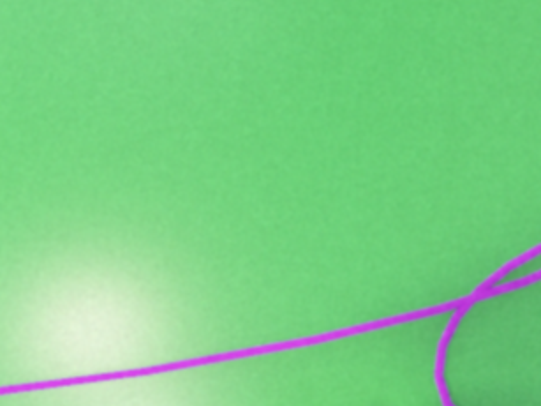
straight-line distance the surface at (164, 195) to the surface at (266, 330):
6.8 cm
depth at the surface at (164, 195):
27.2 cm
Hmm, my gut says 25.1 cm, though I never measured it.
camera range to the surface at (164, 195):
27.2 cm
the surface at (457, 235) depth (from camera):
25.2 cm
